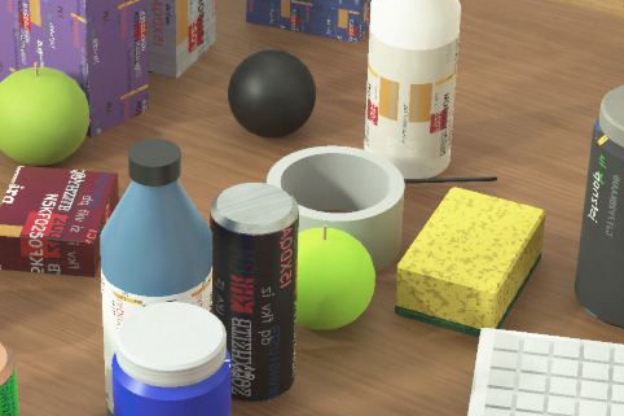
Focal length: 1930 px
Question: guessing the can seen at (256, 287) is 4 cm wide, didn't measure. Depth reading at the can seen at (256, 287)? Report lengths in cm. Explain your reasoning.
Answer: True span ~ 5.0 cm
Edges: (212, 292), (295, 292)
Apparent span = 295 - 212 = 83 px
Depth = focal length * true span / apparent span = 1930 * 5.0 / 83 = 116.3 cm
